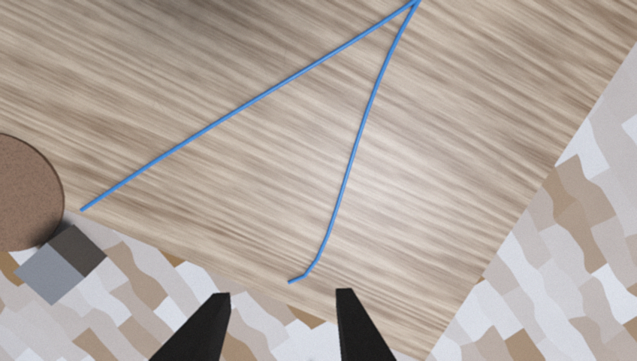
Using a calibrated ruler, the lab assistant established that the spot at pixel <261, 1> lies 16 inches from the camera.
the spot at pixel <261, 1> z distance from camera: 16 inches
